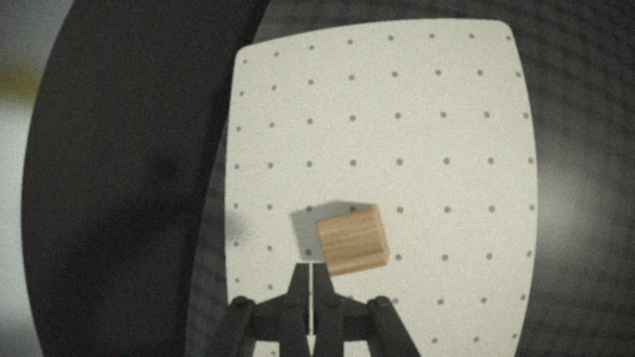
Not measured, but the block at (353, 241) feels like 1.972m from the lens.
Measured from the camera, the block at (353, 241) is 0.21m away.
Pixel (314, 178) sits 0.278m from the camera.
